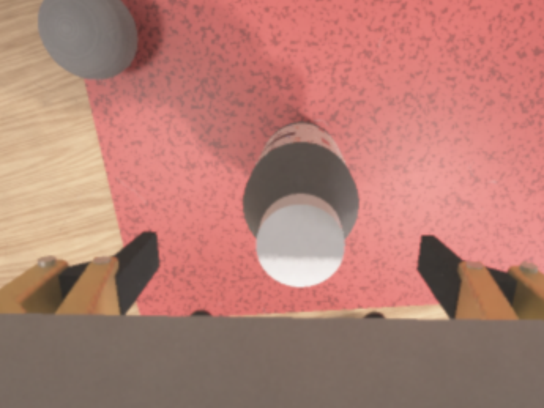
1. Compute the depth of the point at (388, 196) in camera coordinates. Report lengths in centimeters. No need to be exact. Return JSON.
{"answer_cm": 29}
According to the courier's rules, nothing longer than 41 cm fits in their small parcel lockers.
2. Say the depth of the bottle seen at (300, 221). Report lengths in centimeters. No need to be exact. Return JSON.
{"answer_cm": 14}
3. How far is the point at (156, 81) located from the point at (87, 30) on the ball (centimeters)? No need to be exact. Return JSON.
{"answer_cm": 6}
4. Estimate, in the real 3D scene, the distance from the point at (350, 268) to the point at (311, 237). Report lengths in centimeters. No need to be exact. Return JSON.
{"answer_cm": 18}
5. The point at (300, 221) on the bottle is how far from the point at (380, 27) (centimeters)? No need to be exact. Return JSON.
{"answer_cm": 18}
